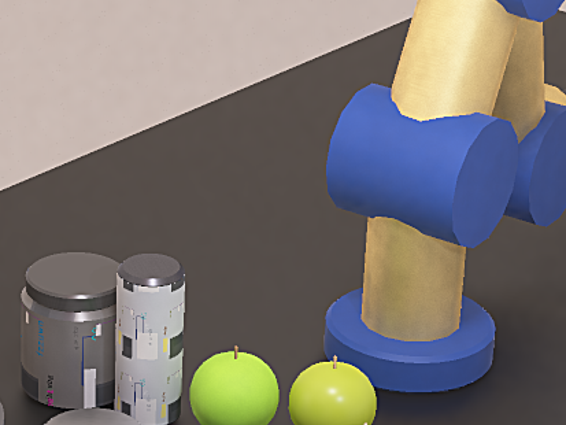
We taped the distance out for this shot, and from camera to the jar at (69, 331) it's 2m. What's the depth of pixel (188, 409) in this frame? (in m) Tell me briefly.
That's 2.1m.
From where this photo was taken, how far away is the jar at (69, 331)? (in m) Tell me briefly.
2m.
